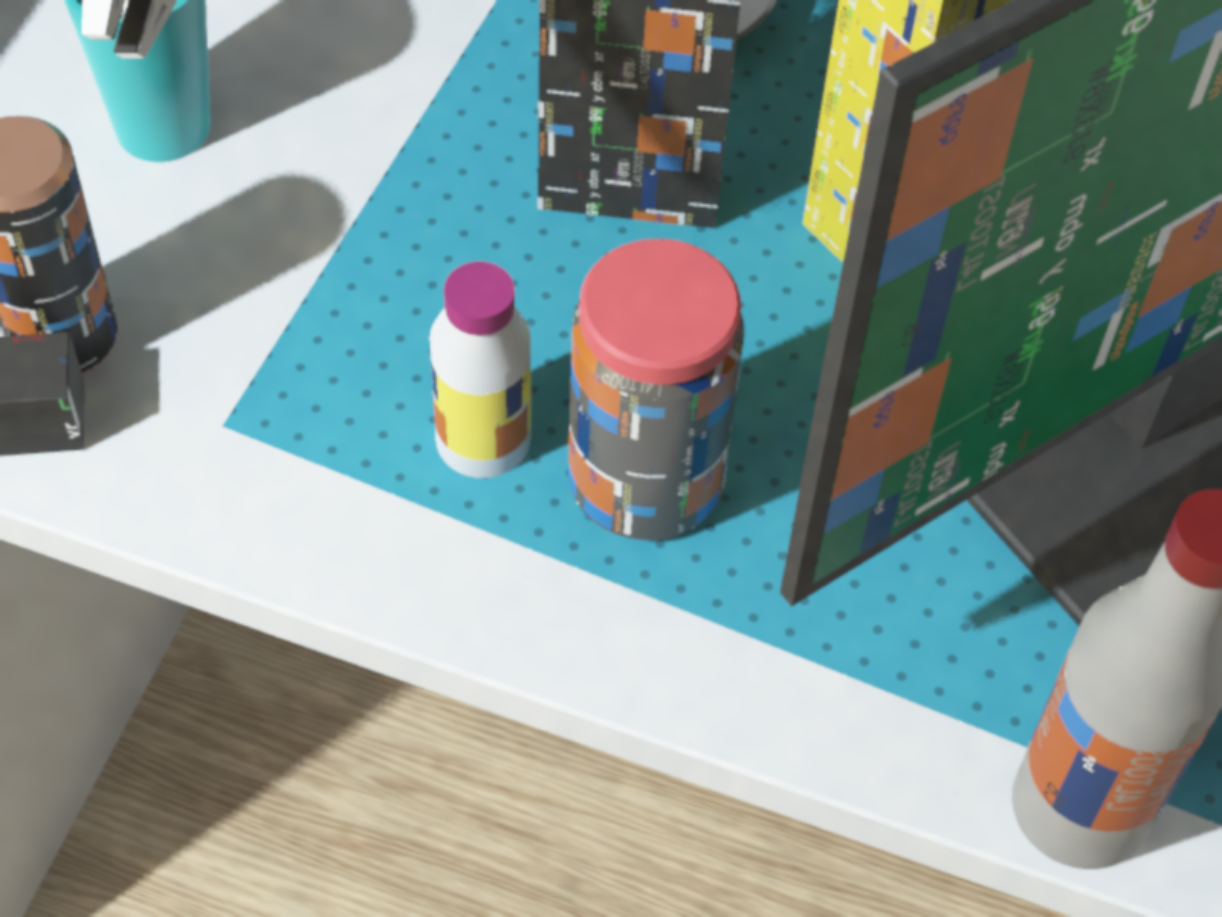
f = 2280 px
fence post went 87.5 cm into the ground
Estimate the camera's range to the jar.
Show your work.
Physical size ≈ 7.0 cm
Endpoints: (571, 378), (734, 400)
Size in the image = √((734 − 571)² + (400 − 378)²) = 164 px
Distance = focal length × physical size / size in the image = 2280 × 7.0 / 164 = 97.3 cm
